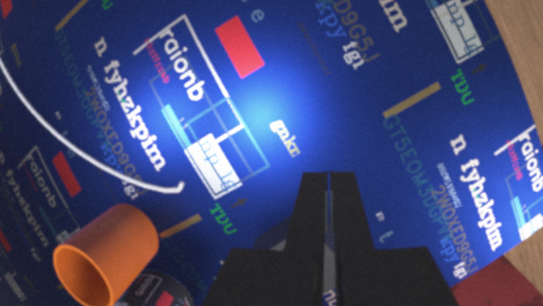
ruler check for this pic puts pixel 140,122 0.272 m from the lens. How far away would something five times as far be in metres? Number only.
1.36

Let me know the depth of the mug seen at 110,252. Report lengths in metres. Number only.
0.23

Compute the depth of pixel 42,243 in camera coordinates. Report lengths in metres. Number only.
0.341

